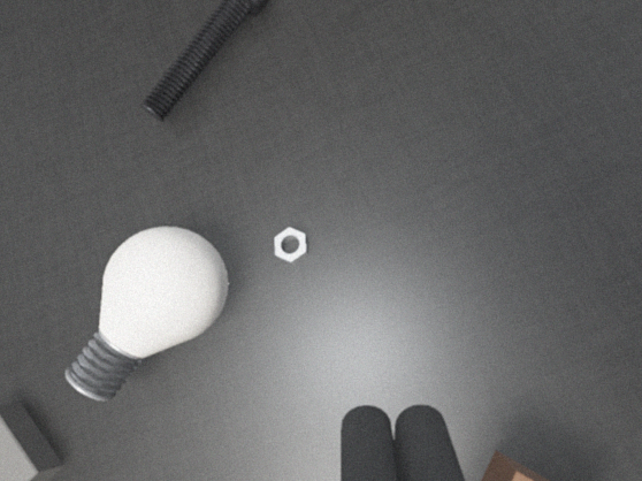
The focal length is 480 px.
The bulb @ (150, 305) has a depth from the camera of 21.1 cm.
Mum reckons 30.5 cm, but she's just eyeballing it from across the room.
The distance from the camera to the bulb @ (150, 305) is 21.1 cm.
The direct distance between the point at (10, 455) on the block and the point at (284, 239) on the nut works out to 17.1 cm.
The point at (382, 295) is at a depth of 24.6 cm.
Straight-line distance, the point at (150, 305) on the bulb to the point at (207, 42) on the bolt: 16.1 cm.
